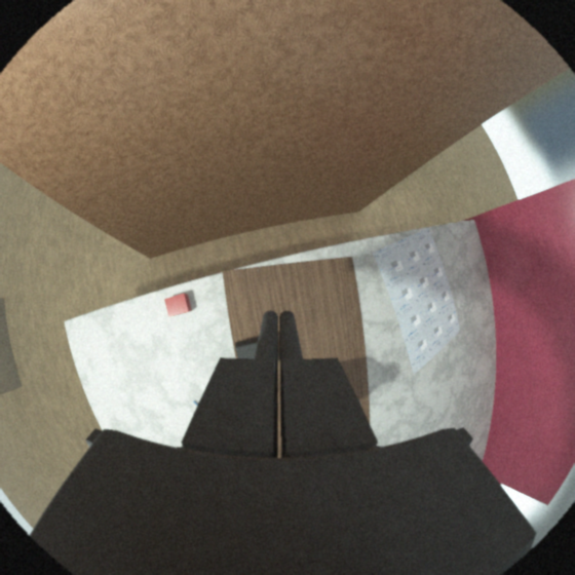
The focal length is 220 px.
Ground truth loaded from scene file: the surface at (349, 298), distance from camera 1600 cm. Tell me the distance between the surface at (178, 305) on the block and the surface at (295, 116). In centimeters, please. 42 cm
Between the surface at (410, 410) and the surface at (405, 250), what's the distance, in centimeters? 38.4 cm
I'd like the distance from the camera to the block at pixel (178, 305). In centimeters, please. 31.2 cm
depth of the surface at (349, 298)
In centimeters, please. I think there's been a mix-up: it looks like 40.5 cm, not 1600 cm.
